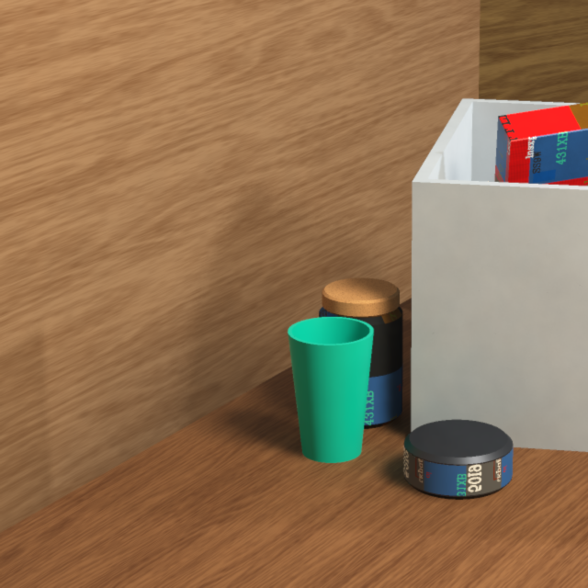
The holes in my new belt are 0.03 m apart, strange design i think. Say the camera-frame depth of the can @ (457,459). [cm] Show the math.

True size ≈ 8.3 cm
Edge pixels: (404, 459), (512, 459)
Apparent size = 512 − 404 = 108 px
Focal length ≈ 1990 px
Distance = focal length × true size ÷ apparent size = 1990 × 8.3 ÷ 108 = 152.9 cm
